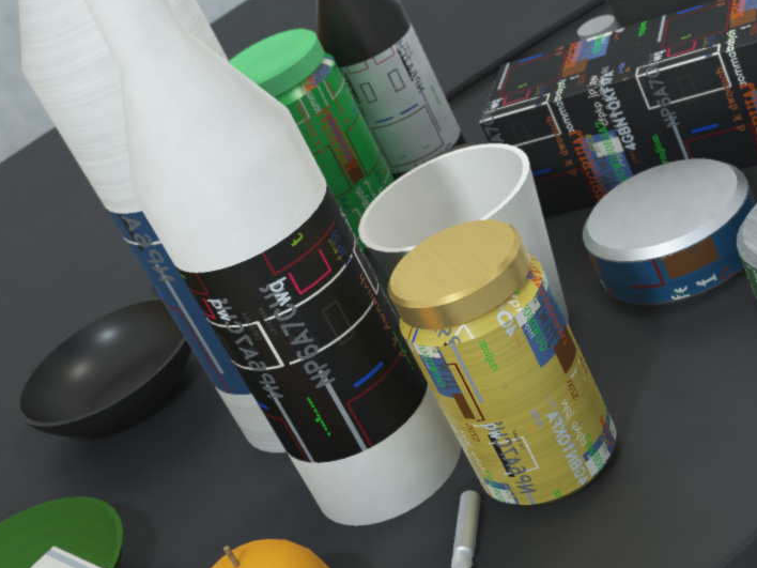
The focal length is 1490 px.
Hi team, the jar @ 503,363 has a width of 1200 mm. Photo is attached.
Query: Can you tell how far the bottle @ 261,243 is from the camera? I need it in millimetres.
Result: About 621 mm.
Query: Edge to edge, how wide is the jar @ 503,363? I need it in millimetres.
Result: I think there's been a mix-up: it looks like 63 mm, not 1200 mm.
